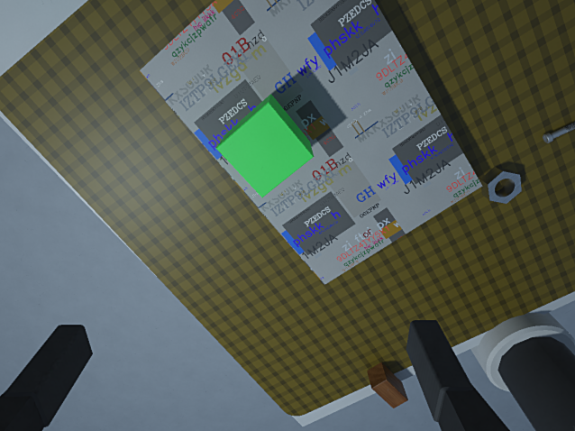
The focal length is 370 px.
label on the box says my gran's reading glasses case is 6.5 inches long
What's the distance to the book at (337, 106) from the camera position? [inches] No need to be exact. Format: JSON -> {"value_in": 11}
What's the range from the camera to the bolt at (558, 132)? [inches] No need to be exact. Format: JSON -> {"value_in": 12}
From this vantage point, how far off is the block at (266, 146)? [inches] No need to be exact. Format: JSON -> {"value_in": 9}
